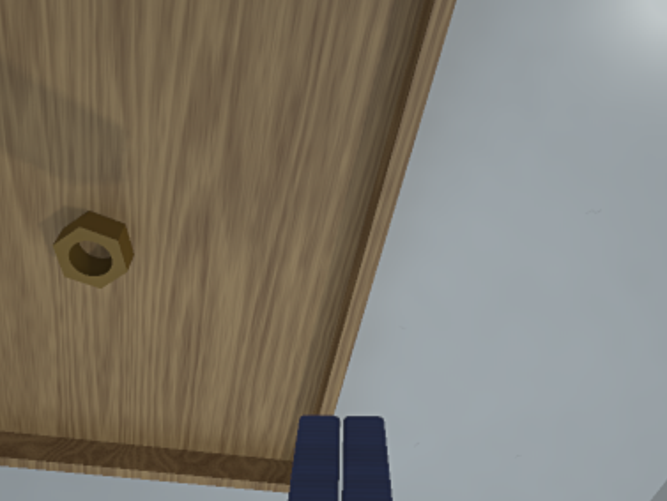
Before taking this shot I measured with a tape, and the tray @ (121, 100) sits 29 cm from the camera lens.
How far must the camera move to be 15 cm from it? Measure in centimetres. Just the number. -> 14
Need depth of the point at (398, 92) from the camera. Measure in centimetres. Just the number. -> 29.2
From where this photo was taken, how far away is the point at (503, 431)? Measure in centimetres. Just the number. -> 41.9
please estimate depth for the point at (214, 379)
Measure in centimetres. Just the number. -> 38
